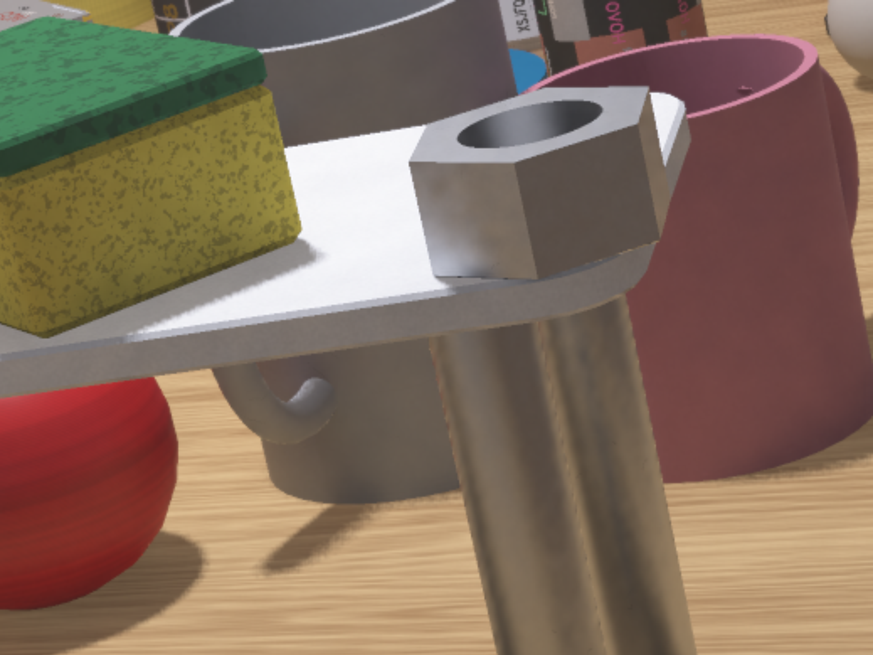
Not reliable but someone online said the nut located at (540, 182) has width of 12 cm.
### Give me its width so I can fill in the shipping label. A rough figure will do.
4 cm

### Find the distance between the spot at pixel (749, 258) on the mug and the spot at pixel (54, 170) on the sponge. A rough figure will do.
24 cm

